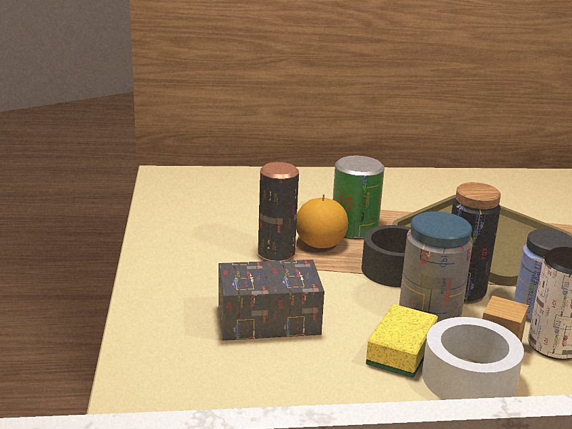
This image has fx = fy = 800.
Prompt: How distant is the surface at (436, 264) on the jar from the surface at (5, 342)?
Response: ~68 in

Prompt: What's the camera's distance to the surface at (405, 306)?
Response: ~39.2 in

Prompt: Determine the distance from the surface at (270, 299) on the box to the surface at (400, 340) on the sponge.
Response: ~6.2 in

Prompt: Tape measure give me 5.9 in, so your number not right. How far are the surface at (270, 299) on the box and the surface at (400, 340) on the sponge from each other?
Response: 5.9 in

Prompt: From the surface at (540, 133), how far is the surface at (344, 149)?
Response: ~14.7 in

